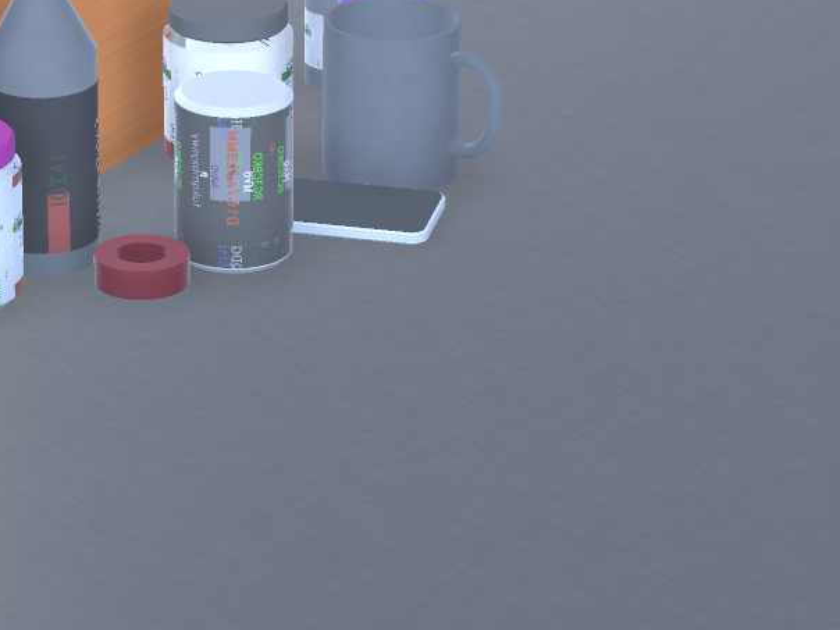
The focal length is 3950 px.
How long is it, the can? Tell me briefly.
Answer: 0.13 meters or so.
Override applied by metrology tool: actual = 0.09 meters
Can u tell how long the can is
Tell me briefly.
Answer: 0.09 meters end to end.
